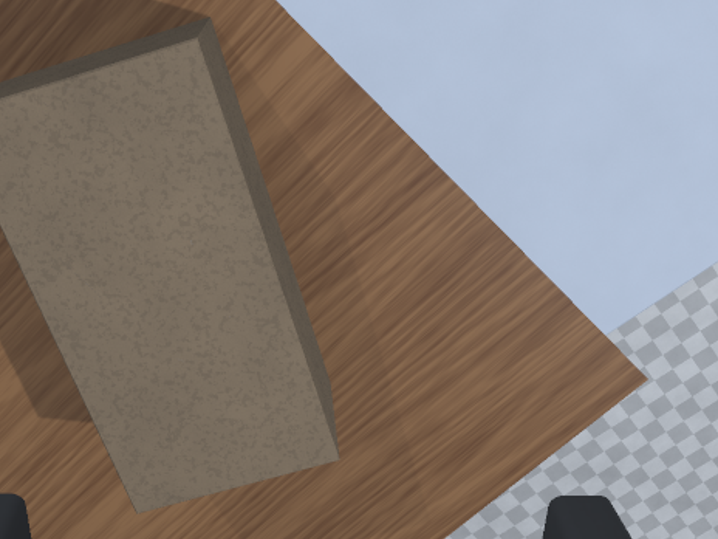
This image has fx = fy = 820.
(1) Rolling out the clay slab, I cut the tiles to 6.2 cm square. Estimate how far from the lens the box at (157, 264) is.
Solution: 32.6 cm.
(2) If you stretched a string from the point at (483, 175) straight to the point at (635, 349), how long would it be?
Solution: 103.8 cm.
